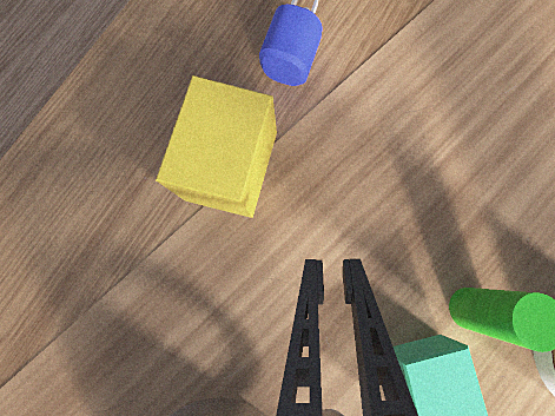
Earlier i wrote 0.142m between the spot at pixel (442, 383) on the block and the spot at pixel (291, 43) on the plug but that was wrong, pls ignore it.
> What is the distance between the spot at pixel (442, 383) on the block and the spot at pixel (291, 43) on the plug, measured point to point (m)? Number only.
0.191
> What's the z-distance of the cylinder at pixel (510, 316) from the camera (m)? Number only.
0.135
